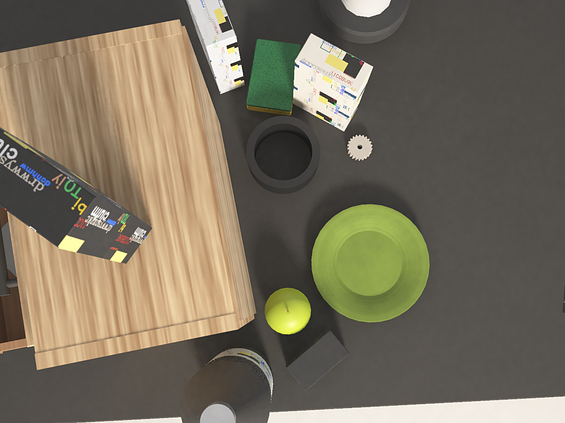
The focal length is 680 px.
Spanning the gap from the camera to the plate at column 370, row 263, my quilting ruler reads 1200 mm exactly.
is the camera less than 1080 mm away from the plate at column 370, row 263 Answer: No.
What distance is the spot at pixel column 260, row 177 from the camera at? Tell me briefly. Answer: The range from the camera to the spot at pixel column 260, row 177 is 1161 mm.
